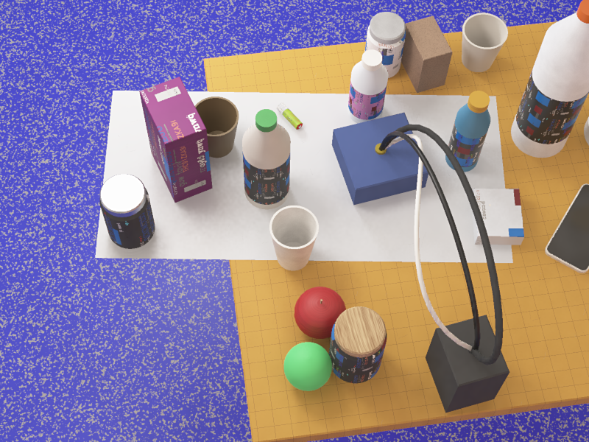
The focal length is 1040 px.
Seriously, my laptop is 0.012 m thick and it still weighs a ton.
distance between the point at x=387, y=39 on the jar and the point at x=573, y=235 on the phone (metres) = 0.4
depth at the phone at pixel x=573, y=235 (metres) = 1.6
